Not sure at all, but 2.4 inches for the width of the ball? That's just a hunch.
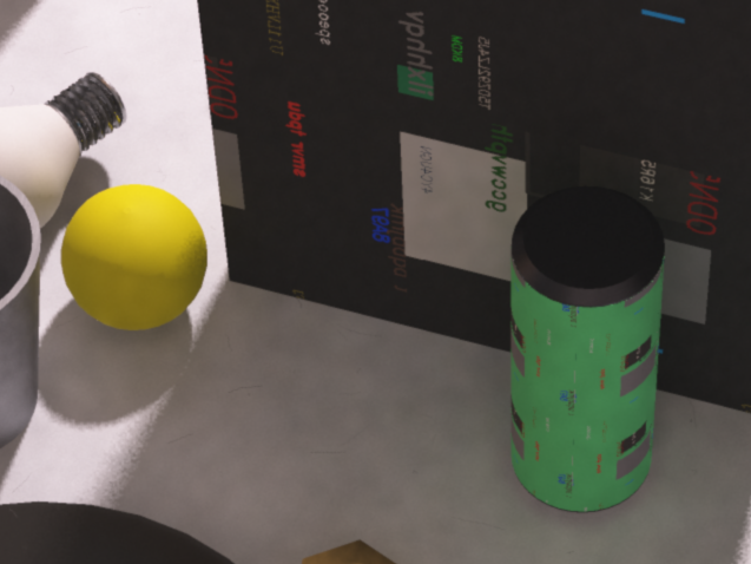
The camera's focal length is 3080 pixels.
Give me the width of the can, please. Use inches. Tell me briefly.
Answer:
Around 2.1 inches, I'd say.
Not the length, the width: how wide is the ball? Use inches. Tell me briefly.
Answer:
2.2 inches or so.
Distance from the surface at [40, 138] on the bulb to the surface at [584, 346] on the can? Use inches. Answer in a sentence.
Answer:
They're about 10.4 inches apart.
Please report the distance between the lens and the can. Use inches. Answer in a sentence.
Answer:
The depth is 41.9 inches.
